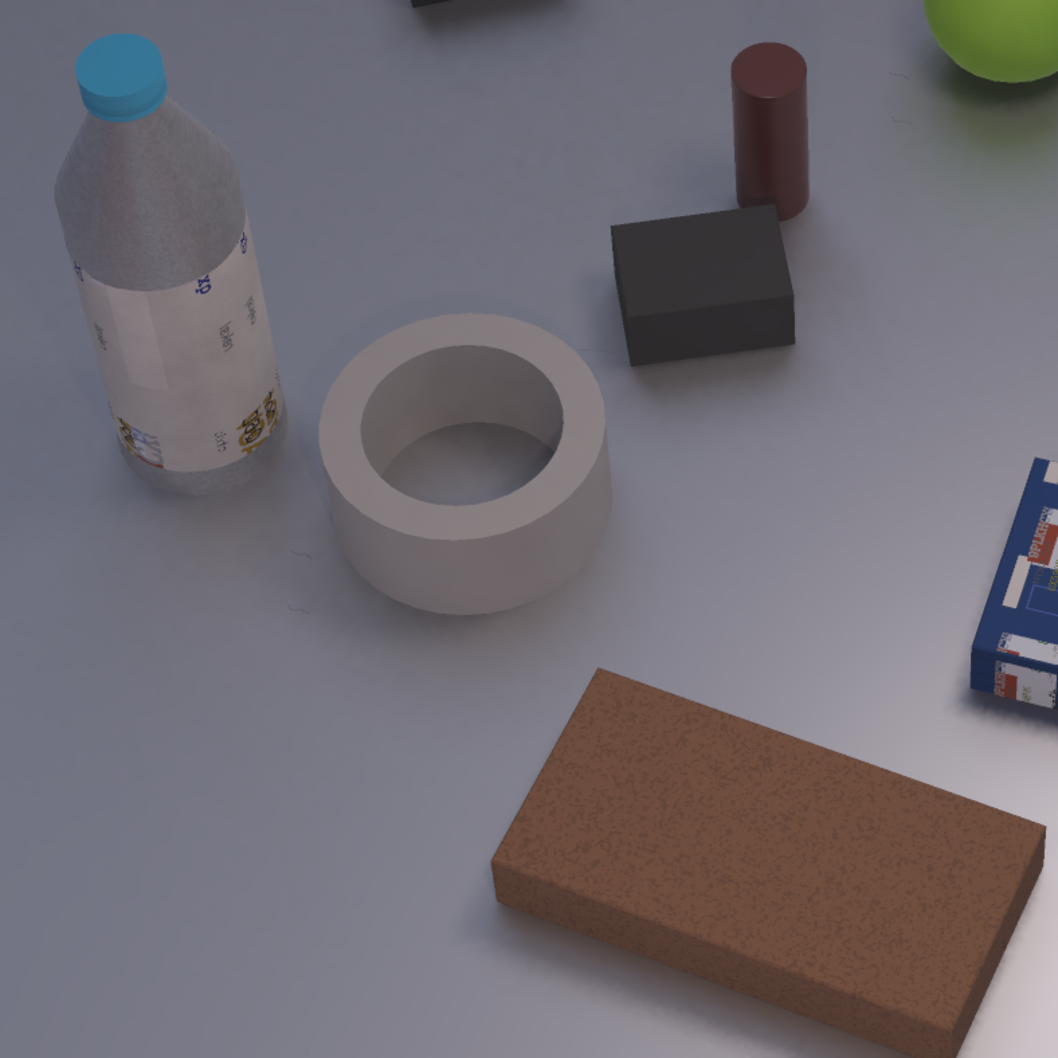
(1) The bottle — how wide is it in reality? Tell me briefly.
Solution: About 0.2 ft across.
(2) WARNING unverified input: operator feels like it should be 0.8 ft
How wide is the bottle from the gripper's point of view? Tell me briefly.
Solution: Approximately 0.2 ft.
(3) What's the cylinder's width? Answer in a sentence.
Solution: I'd put it at 0.1 ft.
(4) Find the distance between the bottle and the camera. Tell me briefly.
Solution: 4.5 ft or so.
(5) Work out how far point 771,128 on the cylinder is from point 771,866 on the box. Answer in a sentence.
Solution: I get 1.1 ft.
